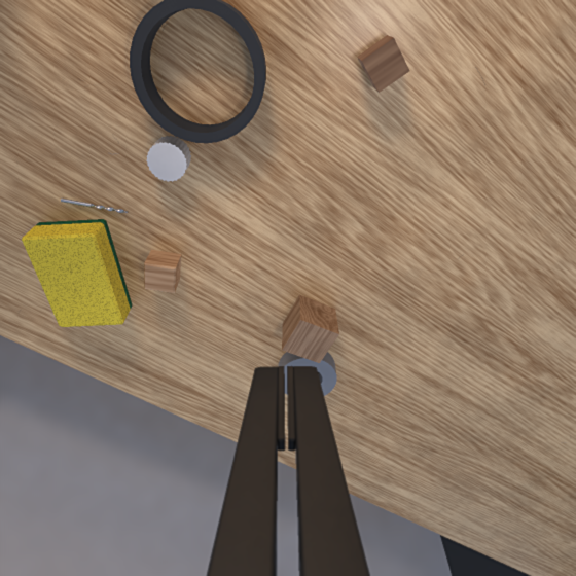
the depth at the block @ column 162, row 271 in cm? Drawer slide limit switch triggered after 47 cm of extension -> The block @ column 162, row 271 sits about 38 cm away.
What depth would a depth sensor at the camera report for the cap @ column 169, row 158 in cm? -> Close to 33.4 cm.
